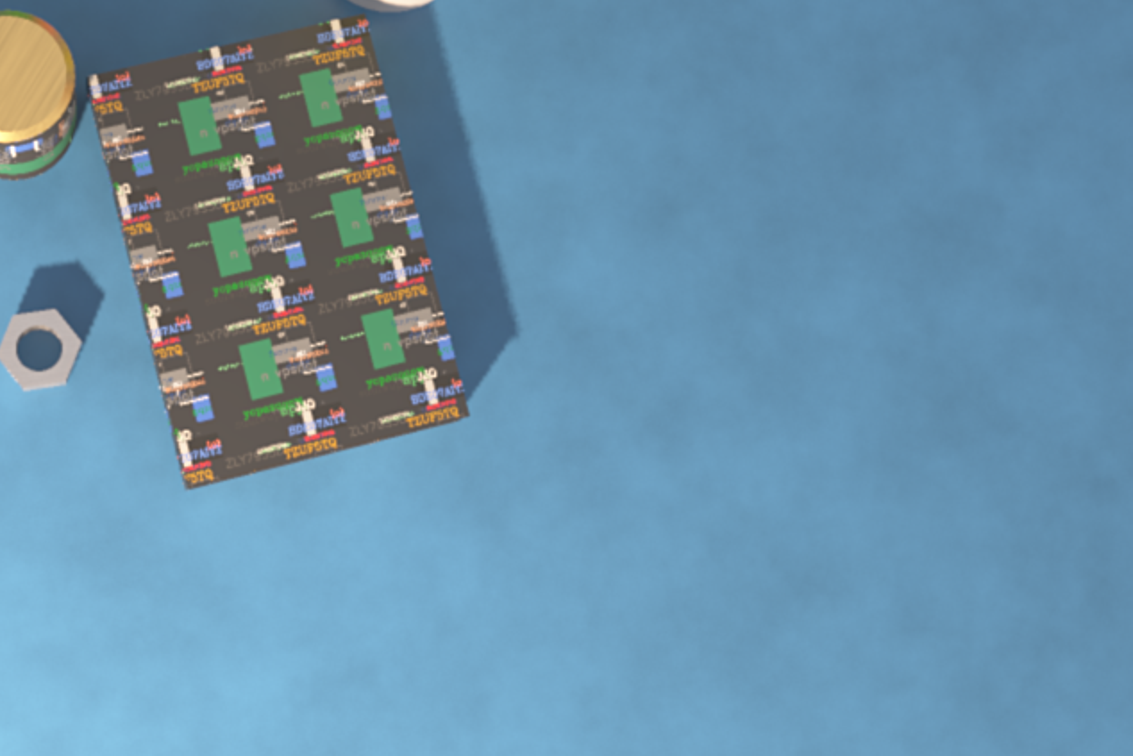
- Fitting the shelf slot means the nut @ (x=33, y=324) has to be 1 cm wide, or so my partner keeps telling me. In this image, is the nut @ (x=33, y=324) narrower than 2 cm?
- Nope.
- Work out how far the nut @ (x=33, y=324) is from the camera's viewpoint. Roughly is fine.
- 125 cm.
